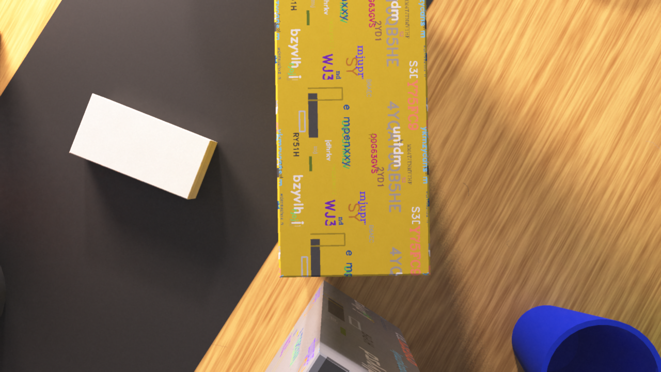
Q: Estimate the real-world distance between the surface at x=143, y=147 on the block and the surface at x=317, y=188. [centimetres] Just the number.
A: 20.9
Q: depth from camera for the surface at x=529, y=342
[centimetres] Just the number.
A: 46.4
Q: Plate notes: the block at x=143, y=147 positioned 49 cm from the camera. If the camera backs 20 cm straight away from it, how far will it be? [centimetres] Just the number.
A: 69
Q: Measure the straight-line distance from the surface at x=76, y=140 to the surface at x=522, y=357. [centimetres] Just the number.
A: 30.8
